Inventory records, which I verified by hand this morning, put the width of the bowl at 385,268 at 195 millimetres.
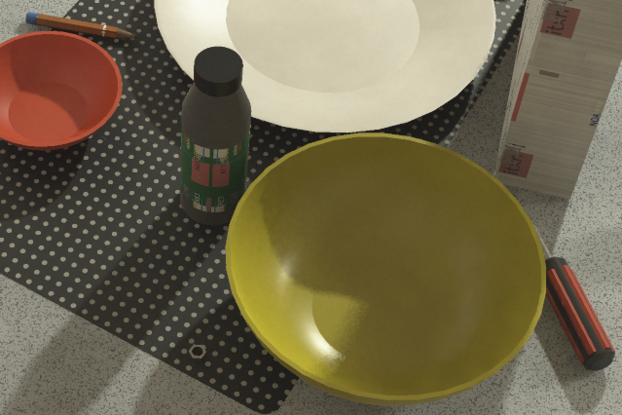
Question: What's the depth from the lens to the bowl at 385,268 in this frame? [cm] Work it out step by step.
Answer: True span ≈ 19.5 cm, as given
Edges: (227, 269), (545, 269)
Span in pixels = 545 - 227 = 318 px
Focal length ≈ 1430 px
Distance from the camera = focal length · true span / span in pixels = 1430 · 19.5 / 318 = 87.7 cm
